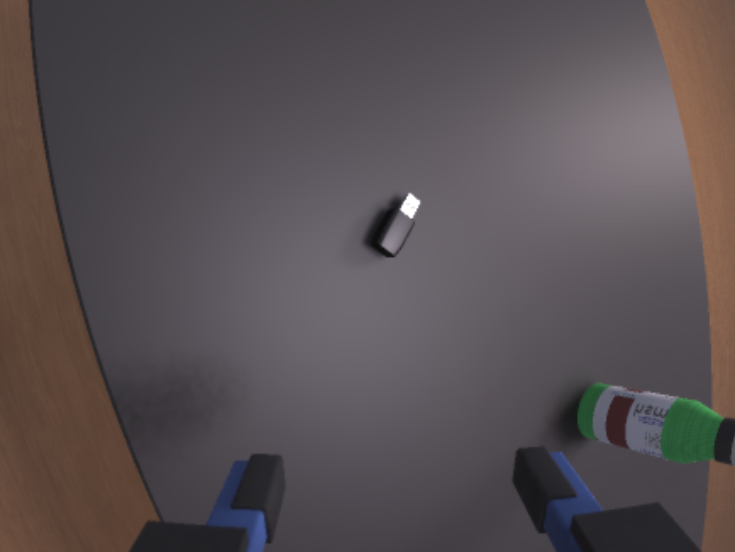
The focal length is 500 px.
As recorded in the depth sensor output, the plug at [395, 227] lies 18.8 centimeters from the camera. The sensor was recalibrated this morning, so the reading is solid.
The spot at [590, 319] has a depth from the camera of 25.6 centimeters.
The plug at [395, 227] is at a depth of 18.8 centimeters.
